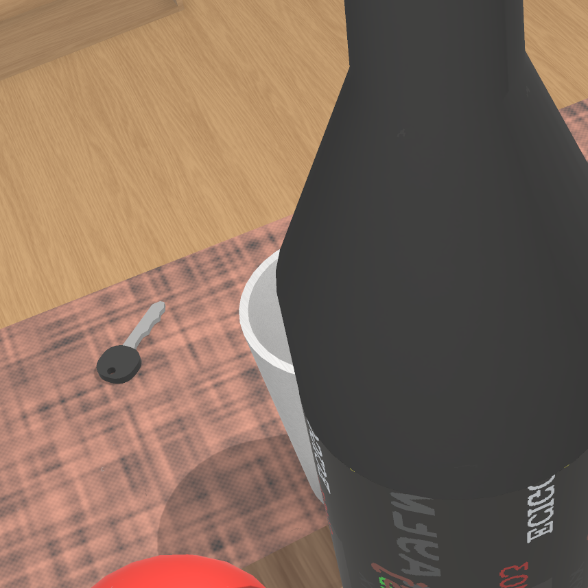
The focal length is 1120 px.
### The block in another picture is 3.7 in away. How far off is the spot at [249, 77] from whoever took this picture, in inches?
71.6 in.

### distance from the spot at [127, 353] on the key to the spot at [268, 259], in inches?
5.1 in.

